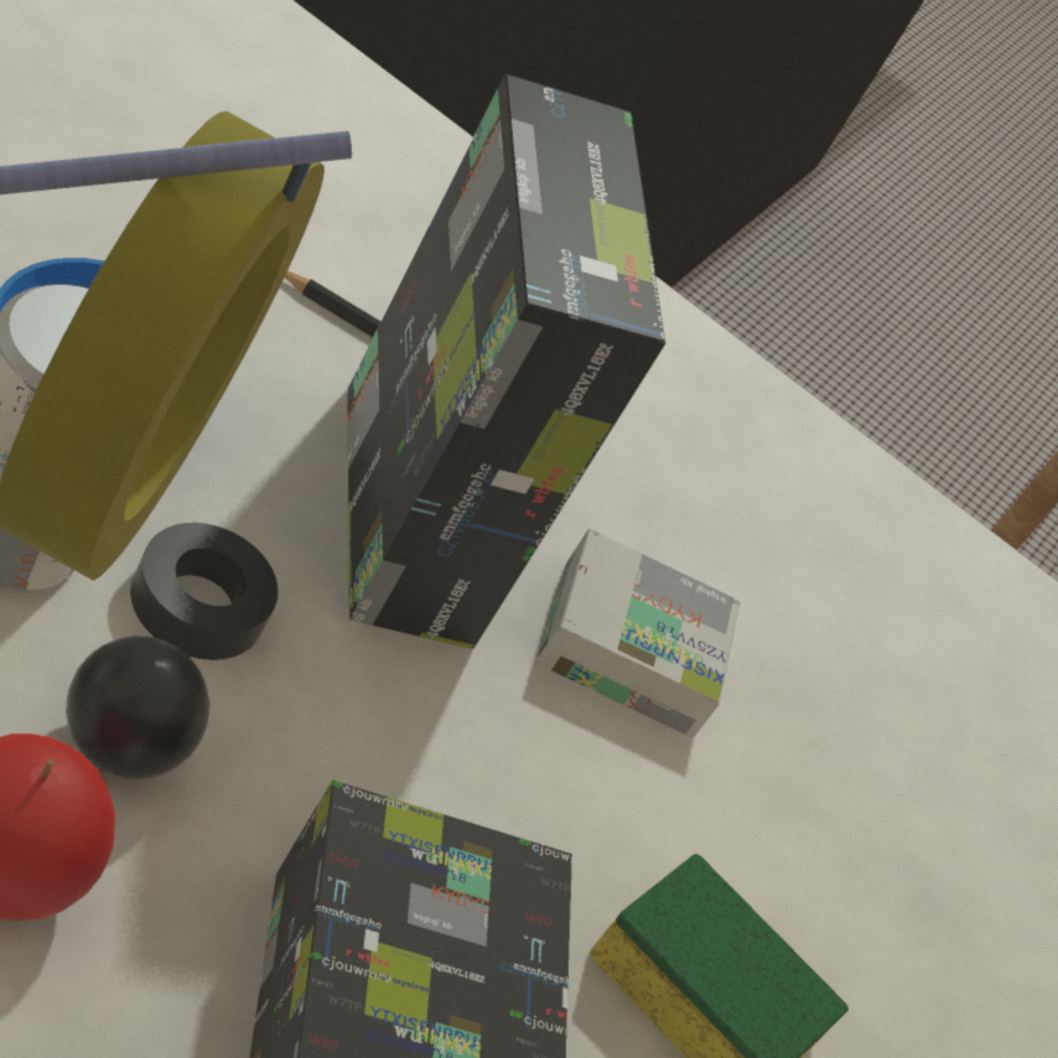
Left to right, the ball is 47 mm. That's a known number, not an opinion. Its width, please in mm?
47 mm
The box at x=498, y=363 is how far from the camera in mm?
Approx. 766 mm
